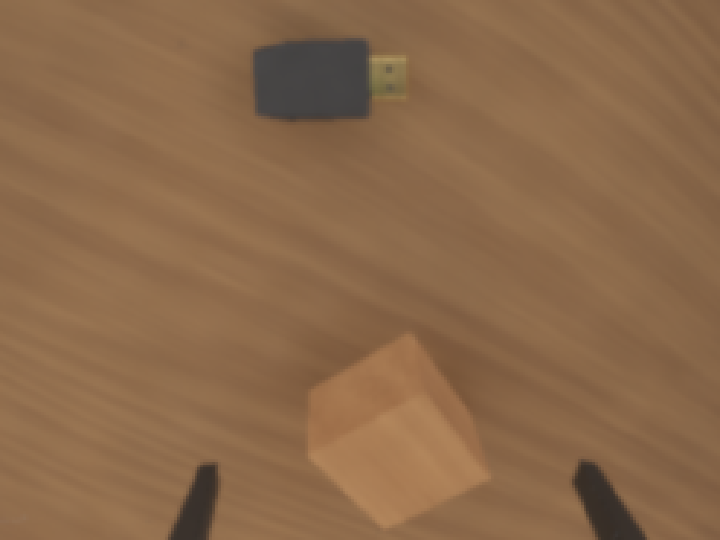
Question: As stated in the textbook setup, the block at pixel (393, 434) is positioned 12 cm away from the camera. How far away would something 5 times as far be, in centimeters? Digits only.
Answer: 60

